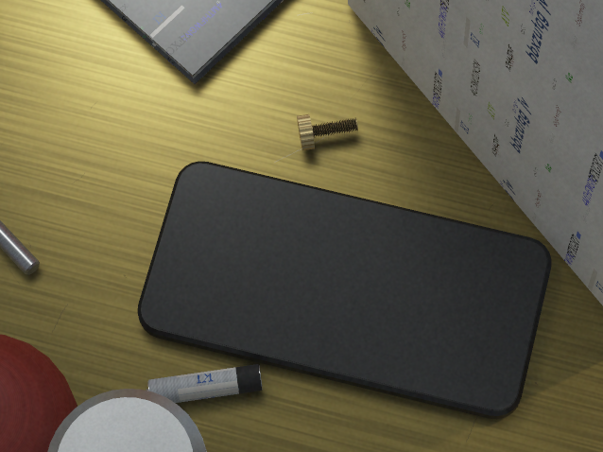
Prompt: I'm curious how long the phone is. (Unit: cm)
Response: 15.6 centimetres

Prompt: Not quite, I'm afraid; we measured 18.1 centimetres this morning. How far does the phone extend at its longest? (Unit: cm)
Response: 18.1 centimetres

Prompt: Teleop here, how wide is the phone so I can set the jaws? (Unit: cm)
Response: 8.8 centimetres

